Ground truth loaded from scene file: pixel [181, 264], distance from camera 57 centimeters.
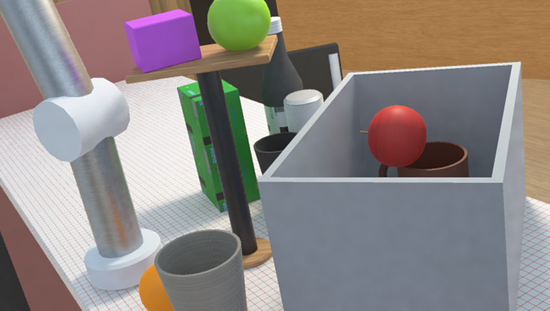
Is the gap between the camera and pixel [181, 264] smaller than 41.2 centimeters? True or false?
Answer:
false
